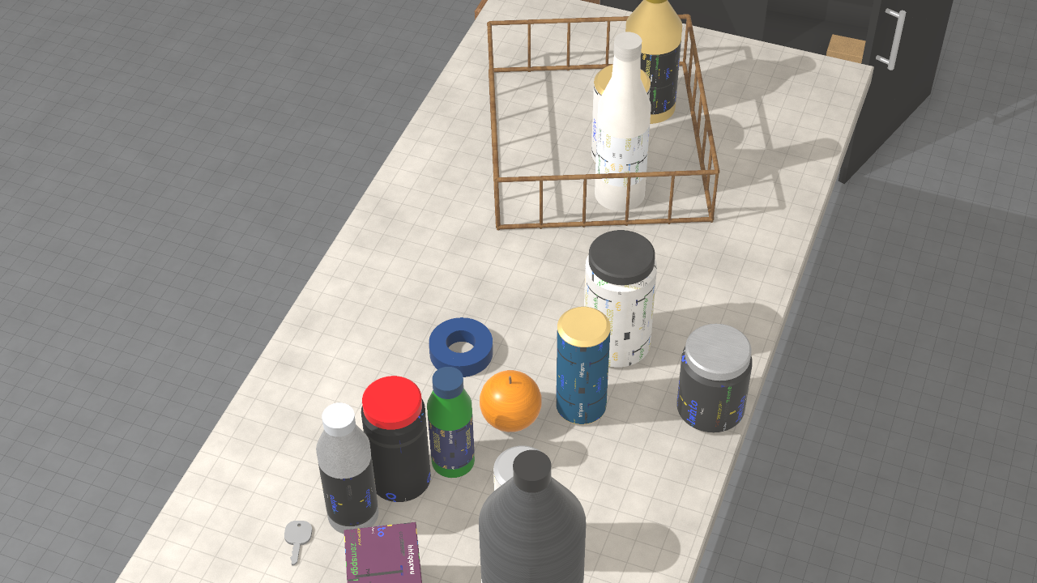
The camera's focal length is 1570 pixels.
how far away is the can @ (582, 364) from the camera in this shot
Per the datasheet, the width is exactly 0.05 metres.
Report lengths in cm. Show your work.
Real span: about 5.0 cm, as given
Edge pixels: (557, 364), (608, 366)
Span in the image = sqrt((608 - 557)^2 + (366 - 364)^2) = 51 px
Depth = focal length * real span / span in the image = 1570 * 5.0 / 51 = 153.9 cm
